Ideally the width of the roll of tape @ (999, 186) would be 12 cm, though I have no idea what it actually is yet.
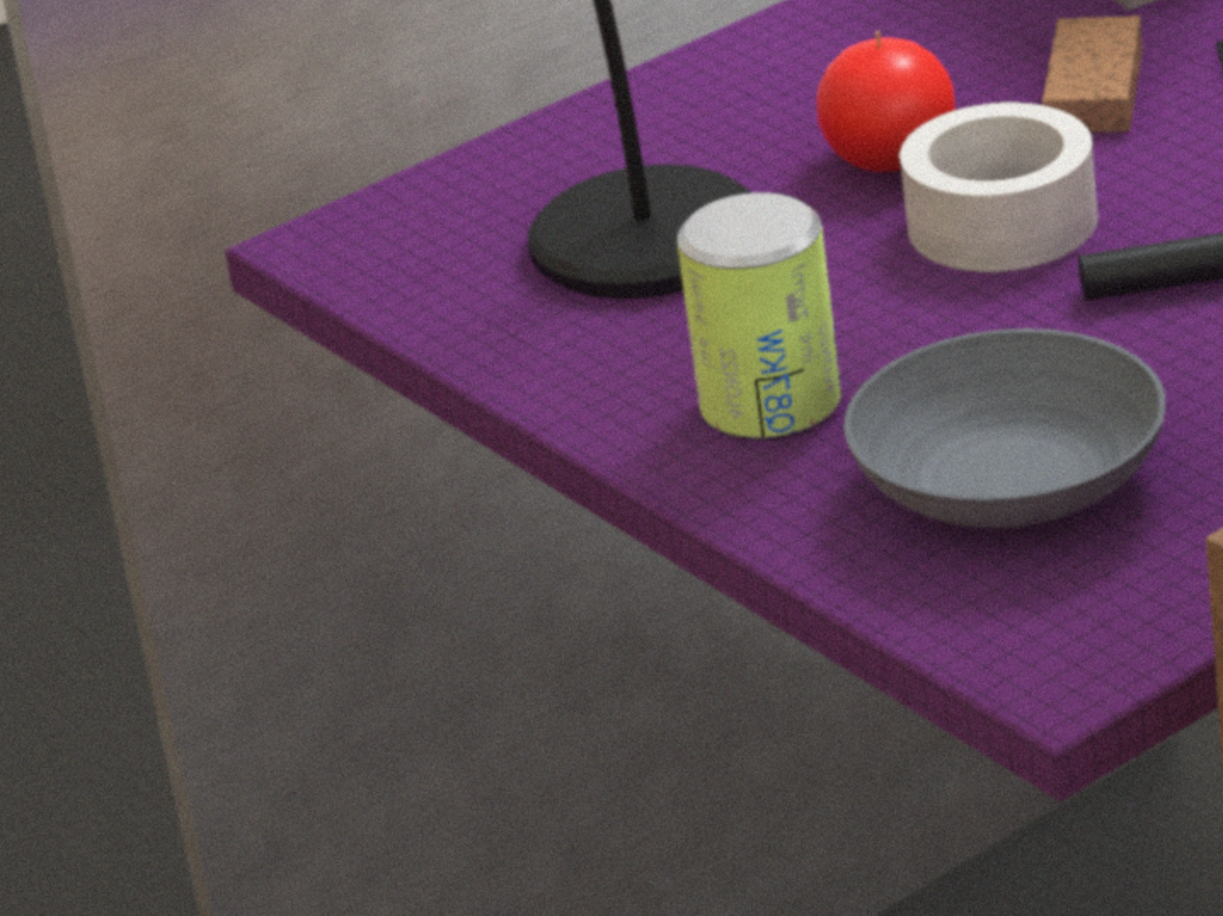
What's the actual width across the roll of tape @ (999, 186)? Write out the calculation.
Distance from the camera: about 244.5 cm
Endpoints: (905, 195), (1094, 179)
Apparent span = sqrt((1094 - 905)^2 + (195 - 179)^2) = 190 px
Focal length: about 4460 px
Real span = distance from the camera * apparent span / focal length = 244.5 * 190 / 4460 = 10.4 cm
